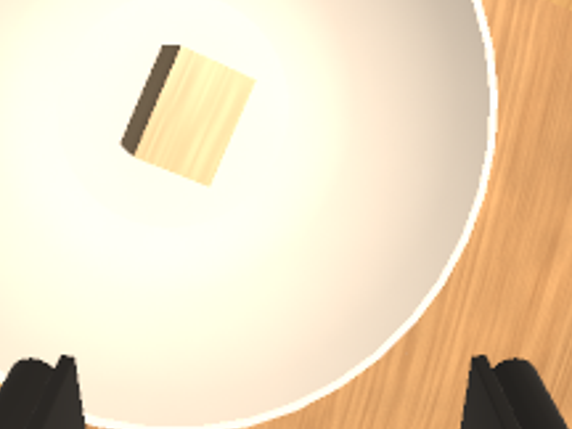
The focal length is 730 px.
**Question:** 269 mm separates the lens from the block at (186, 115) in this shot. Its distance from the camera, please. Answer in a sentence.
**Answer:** Along the camera's viewing axis, the block at (186, 115) is 269 mm out.

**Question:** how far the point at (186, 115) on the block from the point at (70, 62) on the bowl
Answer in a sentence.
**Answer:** The 3D distance between the point at (186, 115) on the block and the point at (70, 62) on the bowl comes to 56 mm.

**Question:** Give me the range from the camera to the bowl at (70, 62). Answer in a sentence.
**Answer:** The distance between the lens and the bowl at (70, 62) is 281 mm.

